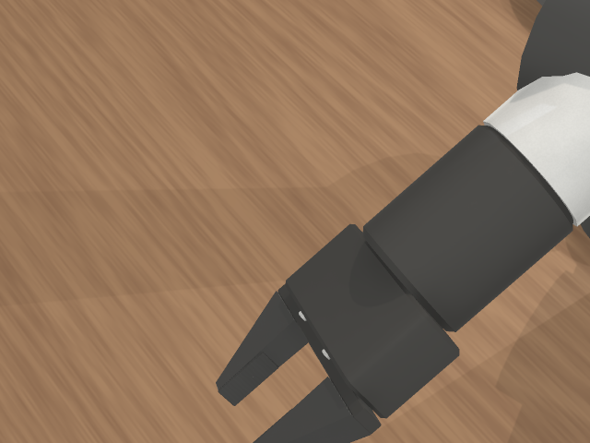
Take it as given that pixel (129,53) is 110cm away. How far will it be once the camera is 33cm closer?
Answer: 77cm
